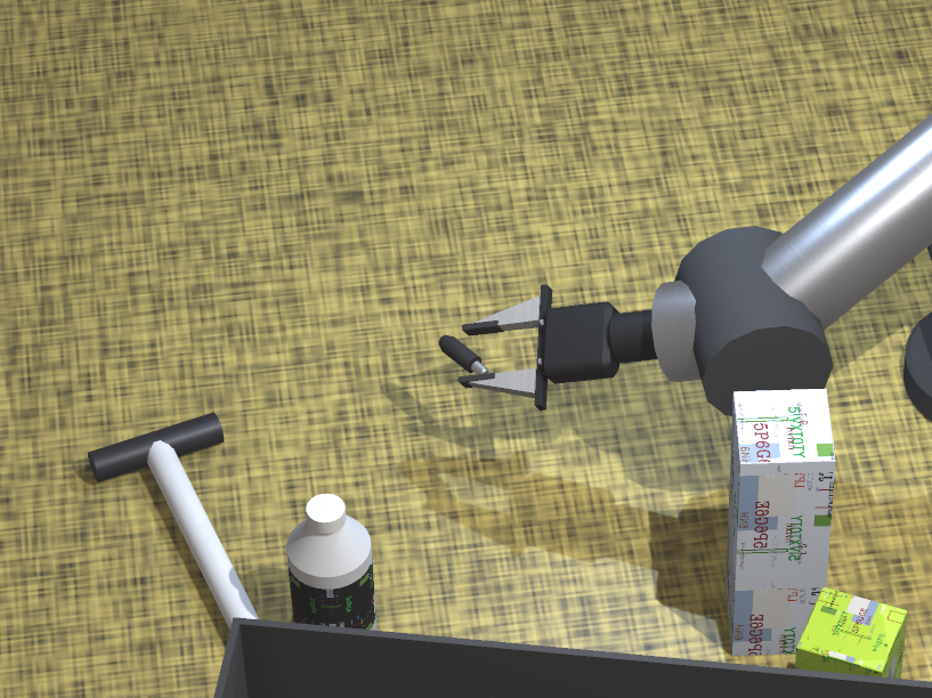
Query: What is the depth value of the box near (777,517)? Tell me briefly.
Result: Looks like 271 cm.
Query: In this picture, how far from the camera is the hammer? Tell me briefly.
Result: 291 cm, roughly.
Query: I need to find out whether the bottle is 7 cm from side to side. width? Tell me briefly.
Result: Close to 6 cm.
